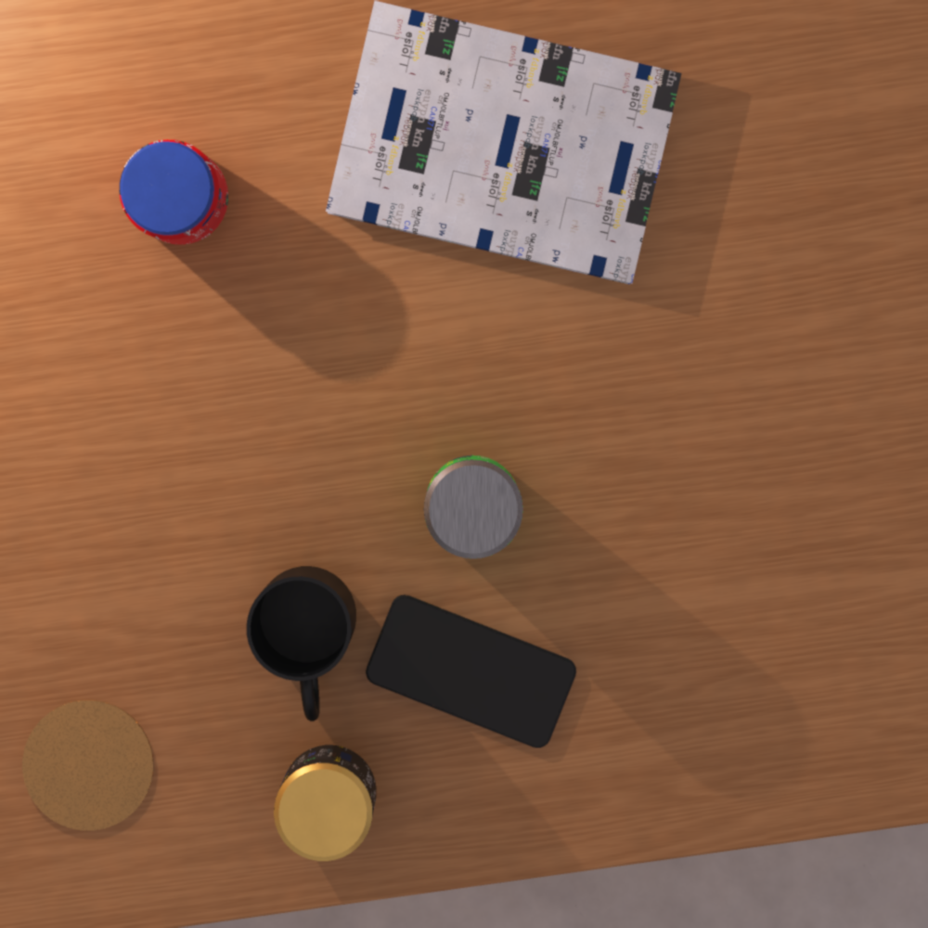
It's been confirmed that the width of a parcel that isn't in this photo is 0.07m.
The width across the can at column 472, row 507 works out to 0.07m.
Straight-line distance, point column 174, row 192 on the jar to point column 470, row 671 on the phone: 0.44m.
